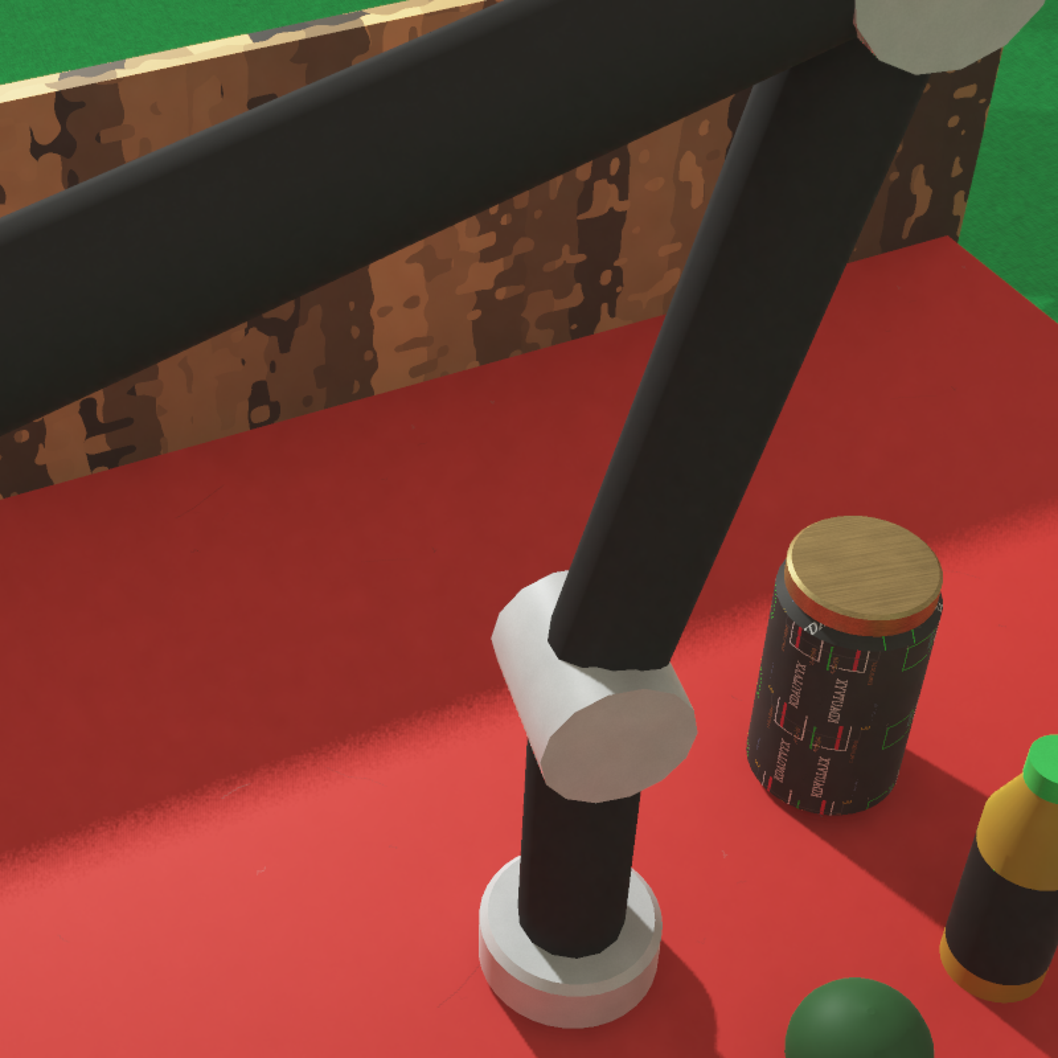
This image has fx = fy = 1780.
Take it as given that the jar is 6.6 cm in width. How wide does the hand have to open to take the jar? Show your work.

Real size ≈ 6.6 cm (as stated)
Answer: 6.6 cm
